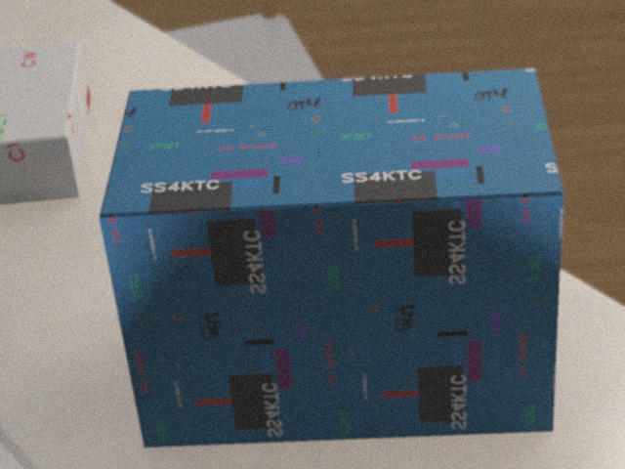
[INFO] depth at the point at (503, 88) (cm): 39.6
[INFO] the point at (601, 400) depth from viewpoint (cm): 41.2
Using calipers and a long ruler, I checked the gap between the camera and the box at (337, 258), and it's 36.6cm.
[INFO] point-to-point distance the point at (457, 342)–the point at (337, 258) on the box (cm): 4.4
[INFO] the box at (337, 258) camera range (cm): 36.6
